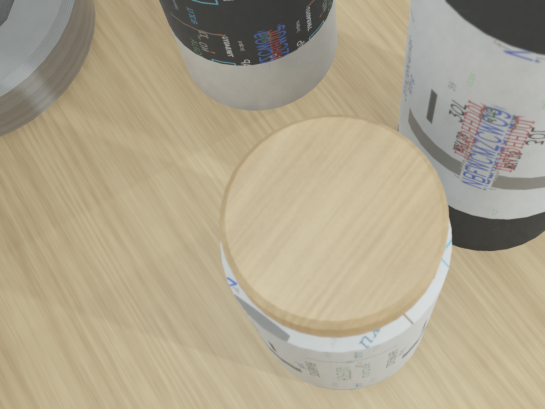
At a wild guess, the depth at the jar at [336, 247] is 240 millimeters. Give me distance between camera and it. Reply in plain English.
The distance between the lens and the jar at [336, 247] is 203 millimeters.
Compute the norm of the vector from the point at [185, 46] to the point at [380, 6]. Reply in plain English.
In the real scene, the point at [185, 46] and the point at [380, 6] are separated by 105 millimeters, point to point.
